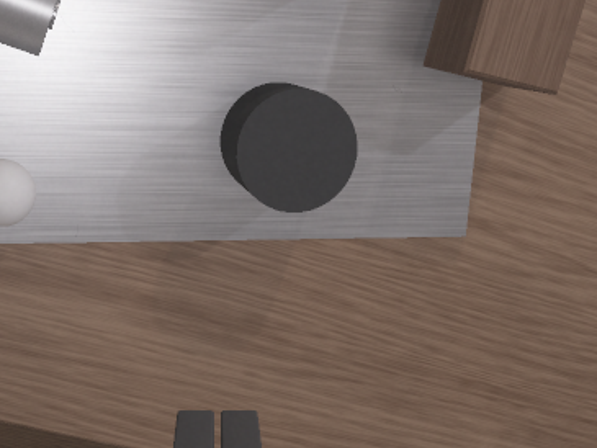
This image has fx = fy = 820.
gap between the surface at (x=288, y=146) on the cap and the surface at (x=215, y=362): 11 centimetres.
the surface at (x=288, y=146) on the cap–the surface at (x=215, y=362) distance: 11 centimetres
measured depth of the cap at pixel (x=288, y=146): 32.1 centimetres
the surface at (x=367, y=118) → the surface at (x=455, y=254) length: 7.9 centimetres
